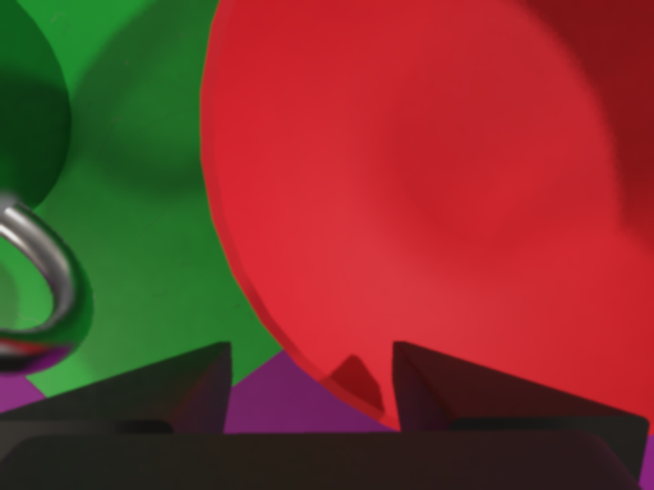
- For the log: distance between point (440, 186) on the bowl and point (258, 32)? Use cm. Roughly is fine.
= 7
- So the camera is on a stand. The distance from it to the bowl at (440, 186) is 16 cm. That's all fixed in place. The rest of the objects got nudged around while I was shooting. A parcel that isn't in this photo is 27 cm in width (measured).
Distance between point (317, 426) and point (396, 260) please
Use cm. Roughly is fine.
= 7
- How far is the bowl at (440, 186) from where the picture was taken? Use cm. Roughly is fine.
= 16
